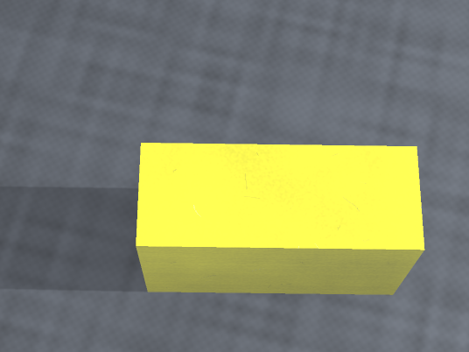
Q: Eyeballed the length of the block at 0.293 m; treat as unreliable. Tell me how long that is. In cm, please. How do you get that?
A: Depth ≈ 19.5 cm
Endpoints: (138, 217), (422, 220)
Apparent size = √((422 − 138)² + (220 − 217)²) = 284 px
Focal length ≈ 810 px
Real size = depth × apparent size ÷ focal length = 19.5 × 284 ÷ 810 = 6.8 cm
